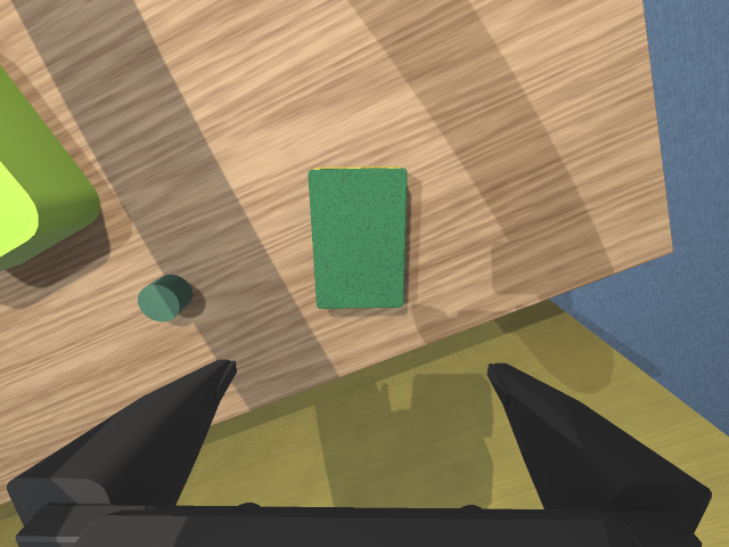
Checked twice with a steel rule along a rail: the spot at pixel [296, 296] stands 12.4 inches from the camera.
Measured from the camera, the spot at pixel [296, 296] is 12.4 inches away.
